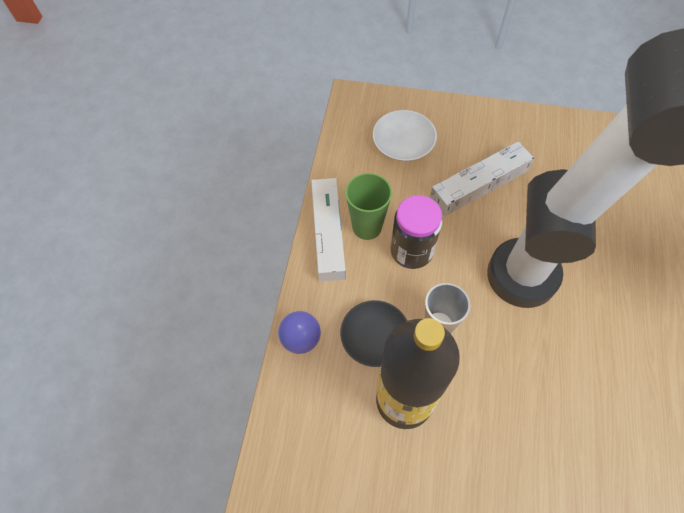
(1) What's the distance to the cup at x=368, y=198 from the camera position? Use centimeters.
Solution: 95.5 cm
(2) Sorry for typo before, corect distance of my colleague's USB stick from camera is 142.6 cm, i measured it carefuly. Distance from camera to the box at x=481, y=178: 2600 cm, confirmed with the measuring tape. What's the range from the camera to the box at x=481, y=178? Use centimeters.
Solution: It looks closer to 98.1 cm, so I'd double-check that 2600 cm.
